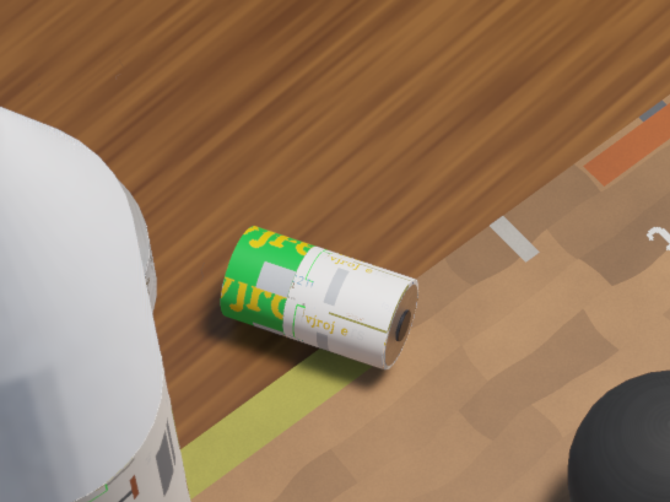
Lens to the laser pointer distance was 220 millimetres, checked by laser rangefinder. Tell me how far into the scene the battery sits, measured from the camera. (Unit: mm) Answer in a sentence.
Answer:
It's 1199 millimetres away.
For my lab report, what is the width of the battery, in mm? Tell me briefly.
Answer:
Roughly 32 millimetres.
